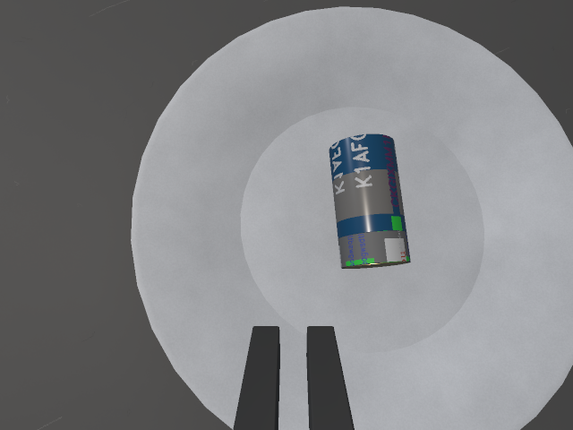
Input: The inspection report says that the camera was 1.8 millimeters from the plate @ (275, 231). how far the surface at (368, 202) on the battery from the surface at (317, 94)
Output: About 77 millimeters.
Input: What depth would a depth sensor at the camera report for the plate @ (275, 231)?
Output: About 207 millimeters, going by the photo. Is 1.8 millimeters a typo?
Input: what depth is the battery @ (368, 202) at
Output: The camera is 181 millimeters from the battery @ (368, 202).
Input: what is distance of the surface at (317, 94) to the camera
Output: 222 millimeters or so.
